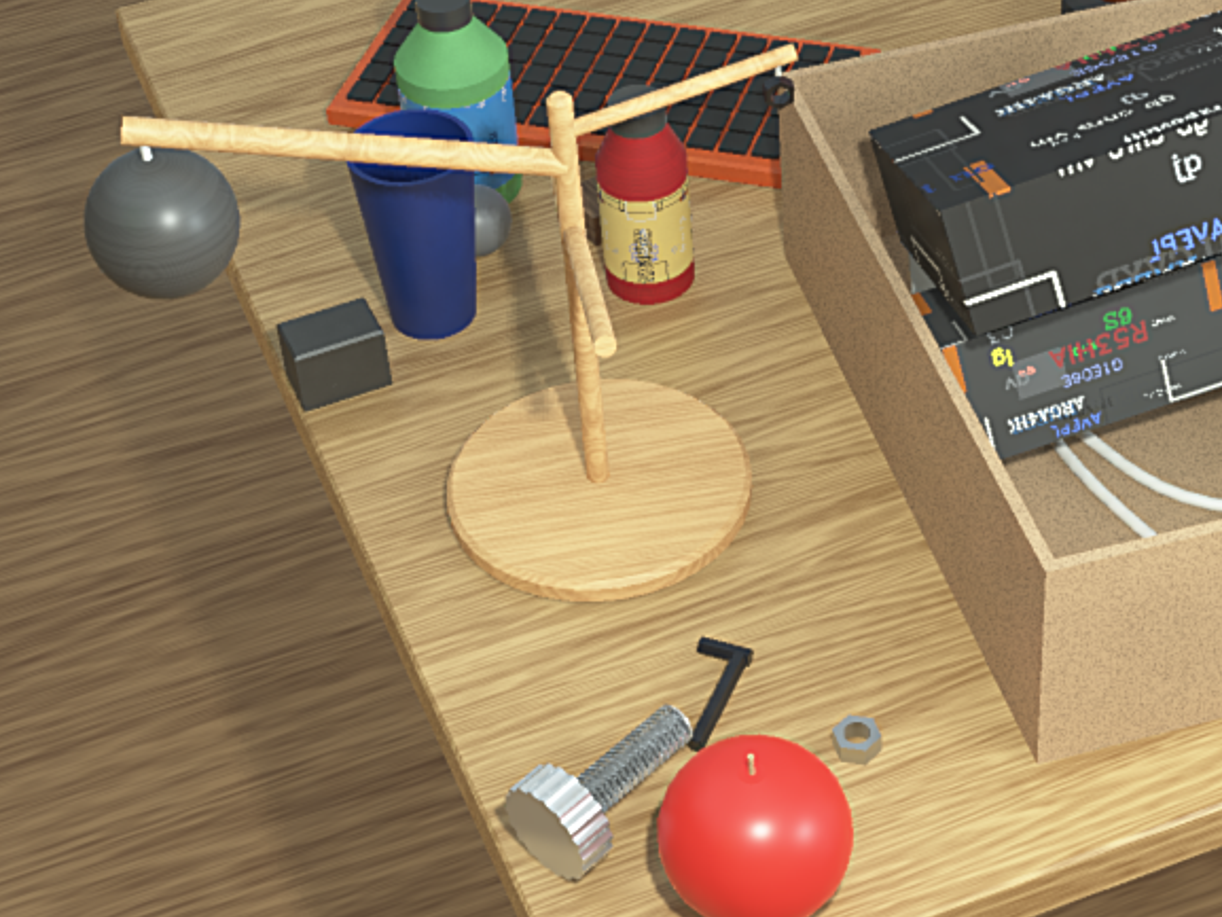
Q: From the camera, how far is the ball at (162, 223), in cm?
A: Roughly 116.4 cm
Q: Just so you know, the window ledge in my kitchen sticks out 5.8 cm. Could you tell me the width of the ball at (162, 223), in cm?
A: Roughly 6.6 cm
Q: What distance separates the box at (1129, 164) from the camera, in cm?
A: Roughly 118.9 cm
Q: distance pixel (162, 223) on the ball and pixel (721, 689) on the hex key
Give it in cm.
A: Roughly 32.6 cm
